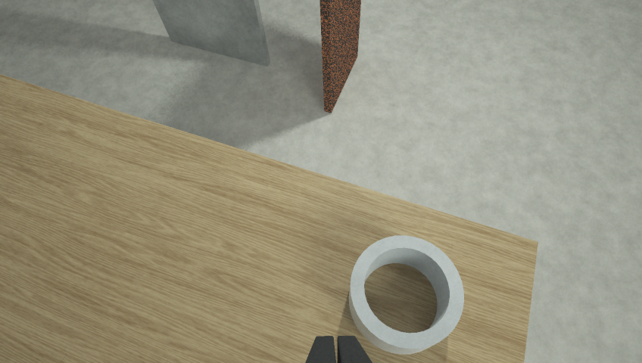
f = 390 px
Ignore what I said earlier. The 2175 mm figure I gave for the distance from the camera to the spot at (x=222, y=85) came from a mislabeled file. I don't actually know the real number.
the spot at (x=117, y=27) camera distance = 2004 mm
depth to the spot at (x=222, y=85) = 1783 mm
